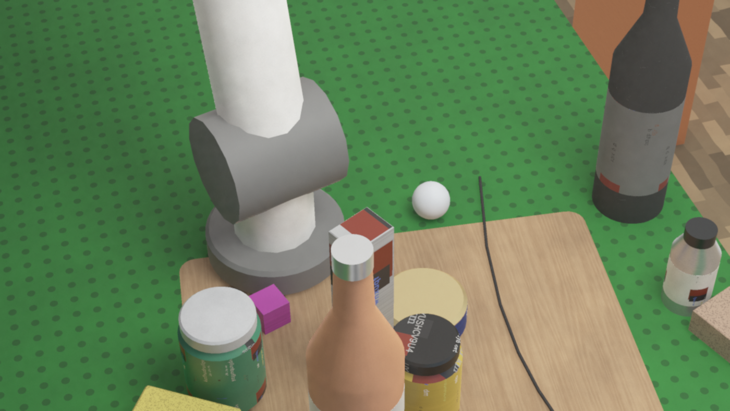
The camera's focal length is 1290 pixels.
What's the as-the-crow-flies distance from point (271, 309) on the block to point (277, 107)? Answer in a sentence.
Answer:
The segment joining point (271, 309) on the block and point (277, 107) has a length of 19.7 cm.
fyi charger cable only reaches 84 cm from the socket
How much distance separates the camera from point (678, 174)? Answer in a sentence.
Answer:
The distance from the camera to point (678, 174) is 255.9 cm.
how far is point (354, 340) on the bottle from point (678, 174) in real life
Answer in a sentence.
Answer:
The segment joining point (354, 340) on the bottle and point (678, 174) has a length of 173.6 cm.
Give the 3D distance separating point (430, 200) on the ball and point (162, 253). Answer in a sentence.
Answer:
A straight line from point (430, 200) on the ball to point (162, 253) would be 28.2 cm long.
